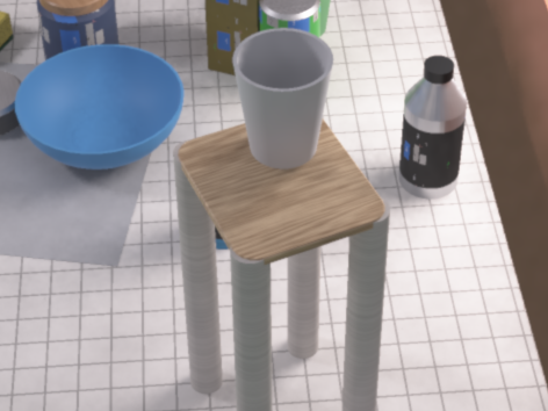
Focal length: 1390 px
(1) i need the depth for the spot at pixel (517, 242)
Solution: Approx. 169.6 cm.
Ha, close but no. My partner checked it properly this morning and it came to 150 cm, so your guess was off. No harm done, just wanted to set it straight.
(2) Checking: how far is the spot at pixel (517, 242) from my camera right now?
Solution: 150 cm.
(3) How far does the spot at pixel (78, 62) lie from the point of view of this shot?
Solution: Approx. 136.6 cm.
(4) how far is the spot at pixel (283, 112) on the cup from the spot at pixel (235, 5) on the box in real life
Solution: Approx. 47.1 cm.
